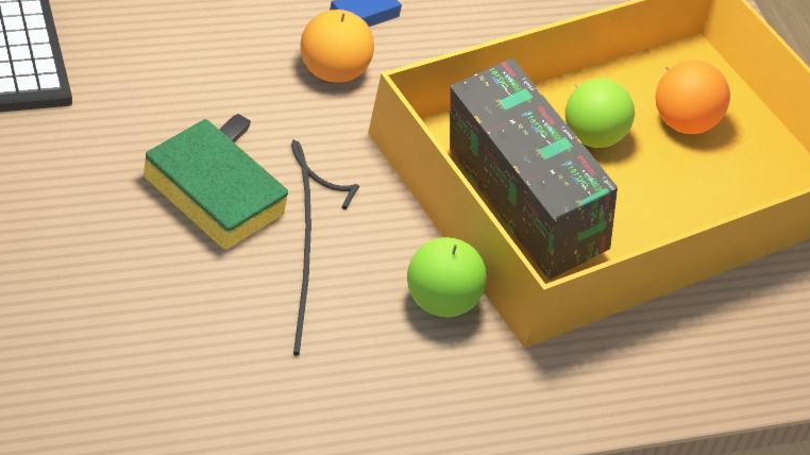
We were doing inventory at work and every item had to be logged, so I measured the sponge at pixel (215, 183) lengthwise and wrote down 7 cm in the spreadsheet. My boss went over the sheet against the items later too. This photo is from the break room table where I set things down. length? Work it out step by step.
True span = 7.0 cm (as stated)
Answer: 7.0 cm
